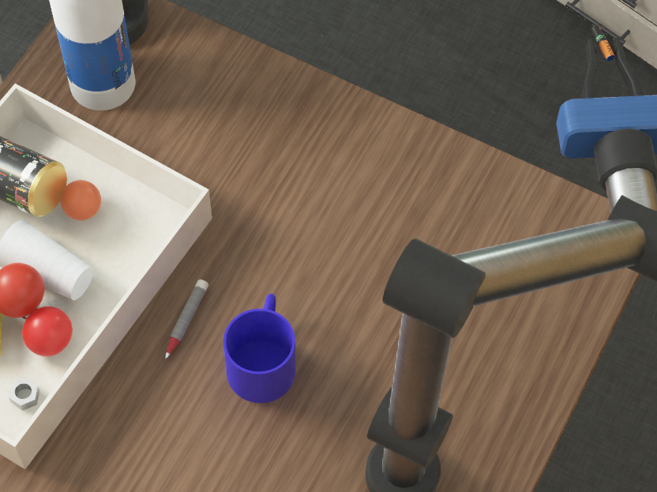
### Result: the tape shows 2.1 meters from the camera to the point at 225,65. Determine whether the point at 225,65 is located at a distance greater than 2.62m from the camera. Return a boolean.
false

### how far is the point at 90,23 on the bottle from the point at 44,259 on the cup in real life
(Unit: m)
~0.29m

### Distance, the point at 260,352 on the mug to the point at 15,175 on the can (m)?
~0.36m

